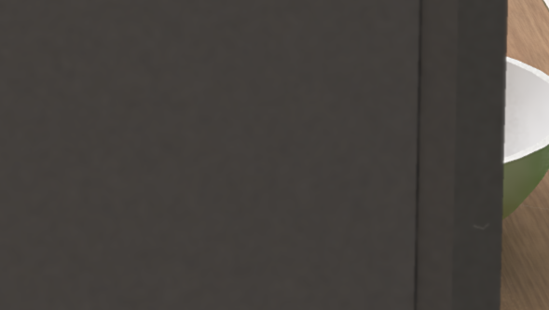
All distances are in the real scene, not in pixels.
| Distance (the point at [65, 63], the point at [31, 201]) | 3.1 cm |
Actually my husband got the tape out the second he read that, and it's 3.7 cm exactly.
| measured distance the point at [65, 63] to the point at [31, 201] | 3.7 cm |
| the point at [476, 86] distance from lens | 63.8 cm |
